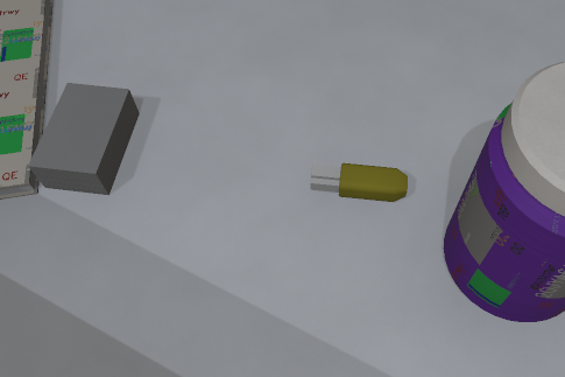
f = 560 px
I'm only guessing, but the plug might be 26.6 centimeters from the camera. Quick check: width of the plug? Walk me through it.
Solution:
Distance ≈ 28.4 cm
Endpoints: (357, 197), (360, 164)
Apparent span = √((360 − 357)² + (197 − 164)²) = 33 px
Actual span = distance × apparent span / focal length = 28.4 × 33 / 560 = 1.7 cm
